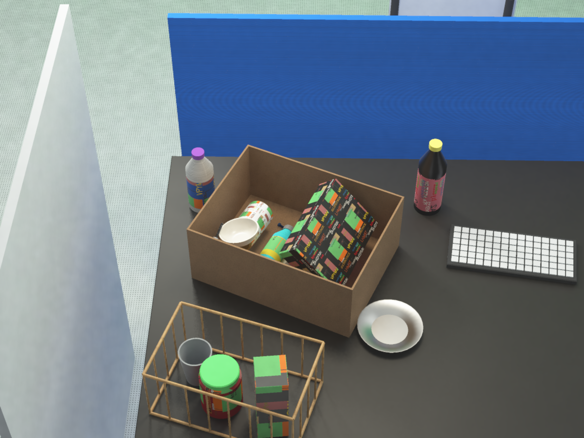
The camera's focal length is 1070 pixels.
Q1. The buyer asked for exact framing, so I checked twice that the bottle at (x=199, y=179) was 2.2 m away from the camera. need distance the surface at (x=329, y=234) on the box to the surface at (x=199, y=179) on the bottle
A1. 0.32 m

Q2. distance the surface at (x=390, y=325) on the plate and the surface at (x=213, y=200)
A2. 0.43 m

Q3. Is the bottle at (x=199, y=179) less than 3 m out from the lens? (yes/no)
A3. Yes

